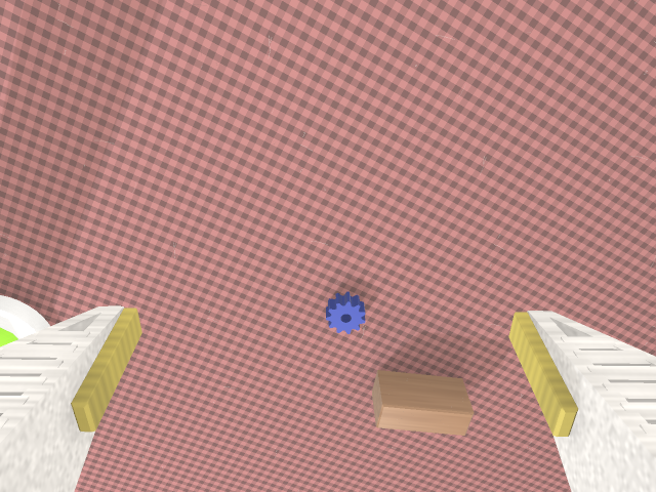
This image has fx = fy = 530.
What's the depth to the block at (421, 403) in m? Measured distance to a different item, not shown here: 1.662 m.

0.457 m

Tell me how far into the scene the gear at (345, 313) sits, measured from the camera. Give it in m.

0.438 m

